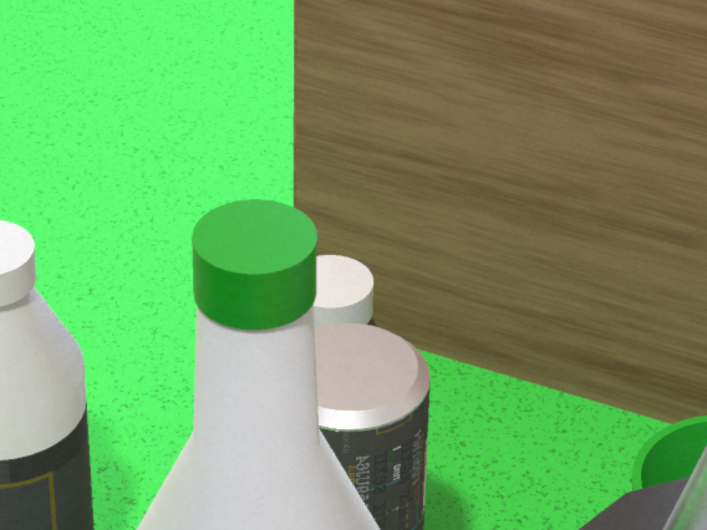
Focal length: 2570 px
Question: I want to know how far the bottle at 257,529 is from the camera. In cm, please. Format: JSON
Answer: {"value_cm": 64.9}

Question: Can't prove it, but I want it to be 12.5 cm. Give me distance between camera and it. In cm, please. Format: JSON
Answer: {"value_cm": 64.9}

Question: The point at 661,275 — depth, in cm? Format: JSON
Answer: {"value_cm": 98.5}

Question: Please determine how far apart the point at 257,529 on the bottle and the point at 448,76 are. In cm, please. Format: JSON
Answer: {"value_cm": 35.9}

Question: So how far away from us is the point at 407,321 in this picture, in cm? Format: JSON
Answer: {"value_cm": 105.4}

